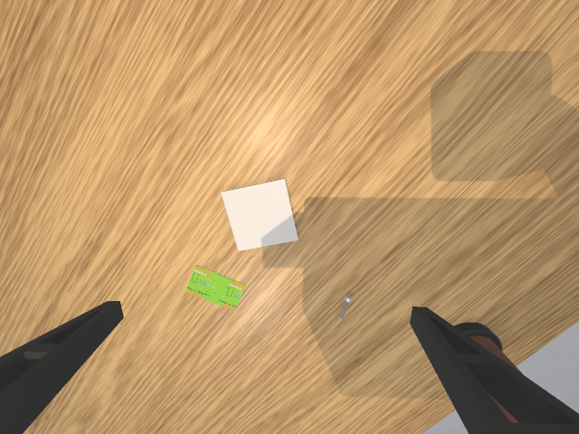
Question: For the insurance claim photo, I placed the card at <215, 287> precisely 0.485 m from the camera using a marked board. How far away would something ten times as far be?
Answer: That comes to 4.85 m.

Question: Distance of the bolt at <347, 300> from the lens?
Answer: Depth: 0.467 m.

